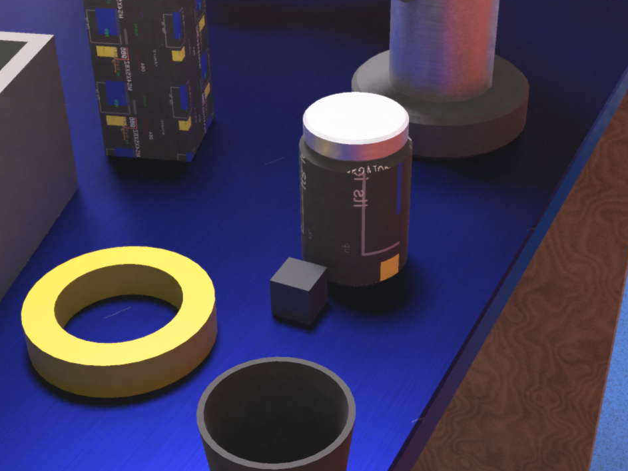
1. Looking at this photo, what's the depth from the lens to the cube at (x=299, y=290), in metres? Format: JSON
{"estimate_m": 0.632}
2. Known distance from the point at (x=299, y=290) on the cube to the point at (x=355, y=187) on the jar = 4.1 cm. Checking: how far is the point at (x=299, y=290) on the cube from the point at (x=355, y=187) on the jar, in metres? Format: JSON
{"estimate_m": 0.041}
